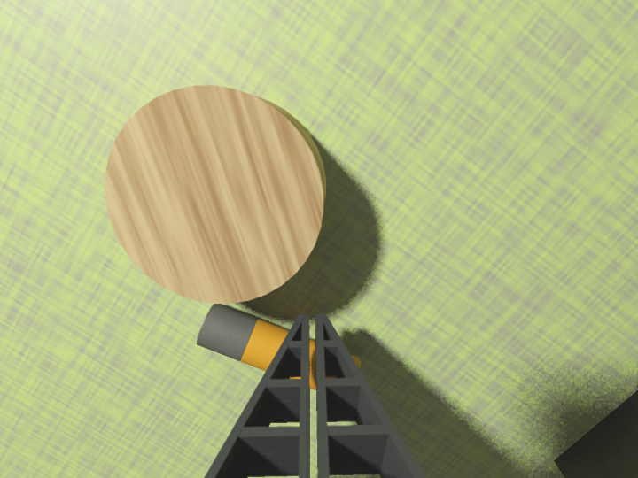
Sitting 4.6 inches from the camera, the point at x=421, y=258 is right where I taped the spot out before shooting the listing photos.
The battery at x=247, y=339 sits 4.4 inches from the camera.
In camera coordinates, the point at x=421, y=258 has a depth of 4.6 inches.
